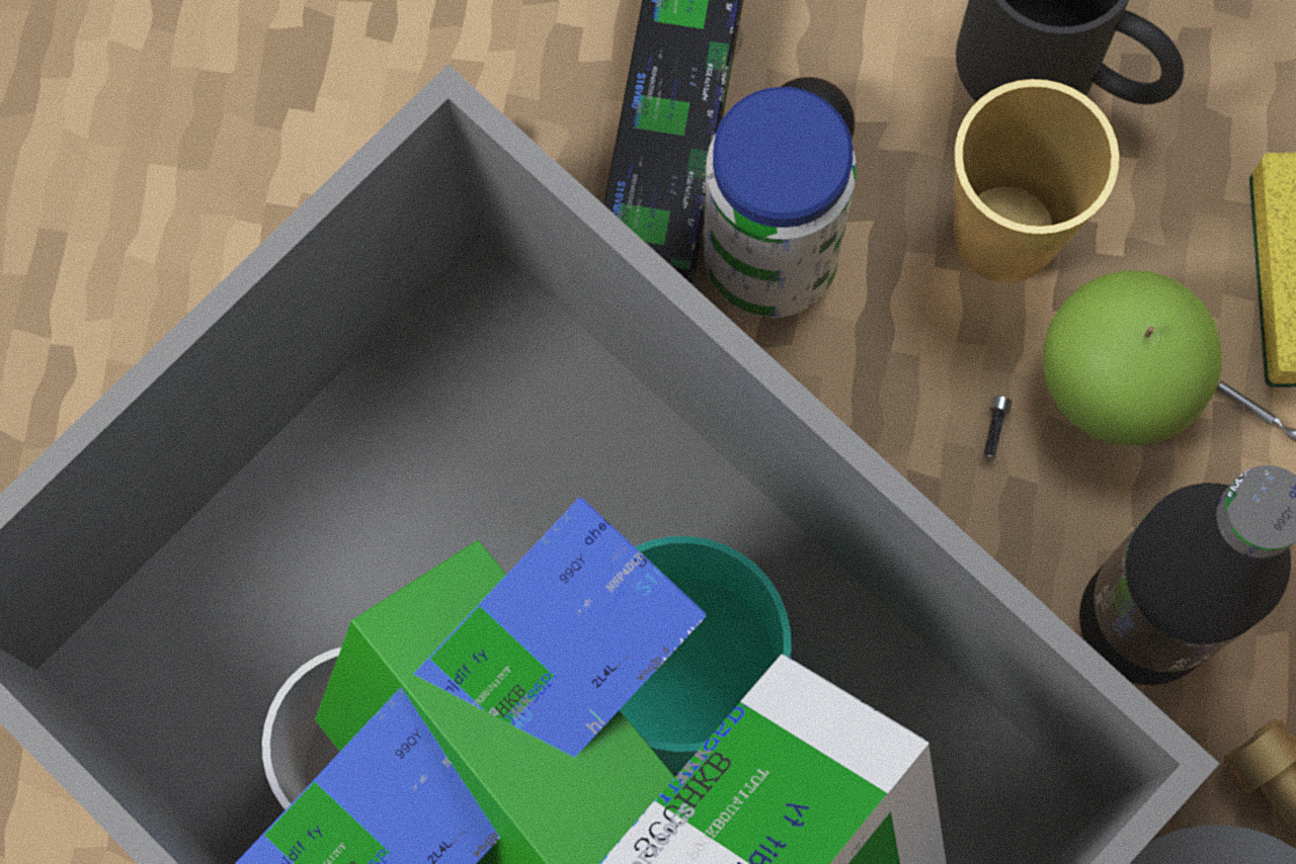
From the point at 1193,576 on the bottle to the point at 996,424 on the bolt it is 7.7in.
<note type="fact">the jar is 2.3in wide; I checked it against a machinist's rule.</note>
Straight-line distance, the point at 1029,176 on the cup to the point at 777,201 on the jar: 6.9in.
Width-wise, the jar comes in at 2.3in.
